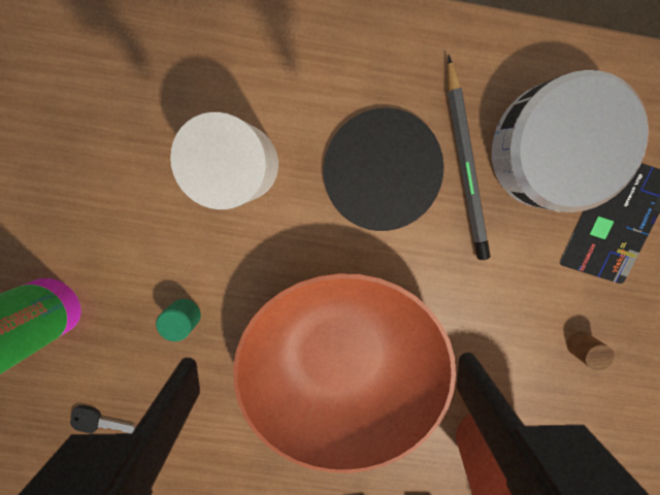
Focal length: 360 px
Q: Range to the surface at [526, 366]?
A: 0.29 m.
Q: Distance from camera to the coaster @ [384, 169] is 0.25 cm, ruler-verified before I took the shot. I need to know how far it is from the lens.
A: 0.25 cm can't be right. It looks like about 0.252 m.
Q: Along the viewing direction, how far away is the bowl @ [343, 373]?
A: 0.287 m.
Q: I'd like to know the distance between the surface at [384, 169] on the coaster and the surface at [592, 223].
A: 0.16 m.
